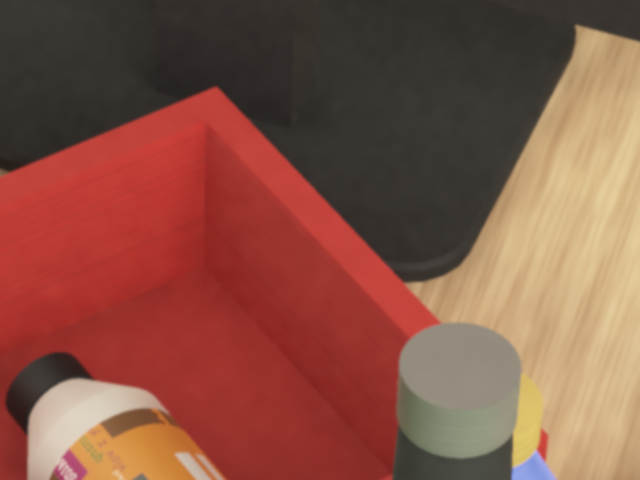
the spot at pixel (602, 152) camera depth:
1.41 m
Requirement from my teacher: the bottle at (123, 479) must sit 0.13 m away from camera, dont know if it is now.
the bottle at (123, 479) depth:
1.21 m
